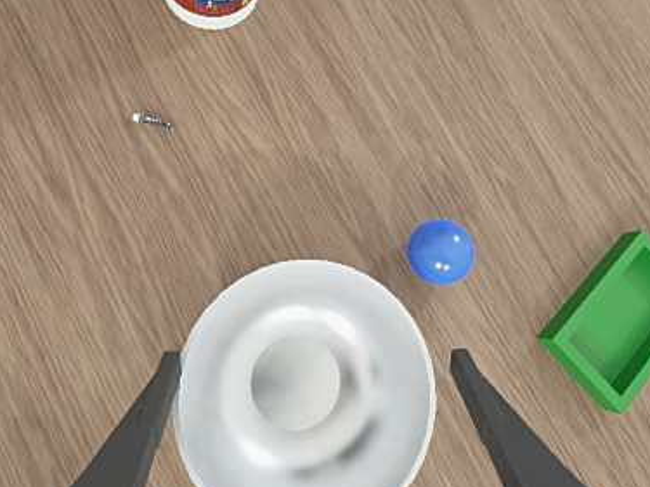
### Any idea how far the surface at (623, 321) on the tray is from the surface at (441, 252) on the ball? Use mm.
149 millimeters.

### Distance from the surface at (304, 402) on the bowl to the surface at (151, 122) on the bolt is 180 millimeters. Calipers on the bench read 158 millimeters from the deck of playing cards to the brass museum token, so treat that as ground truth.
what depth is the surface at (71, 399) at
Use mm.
284 millimeters.

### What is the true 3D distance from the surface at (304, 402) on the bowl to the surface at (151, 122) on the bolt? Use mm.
180 millimeters.

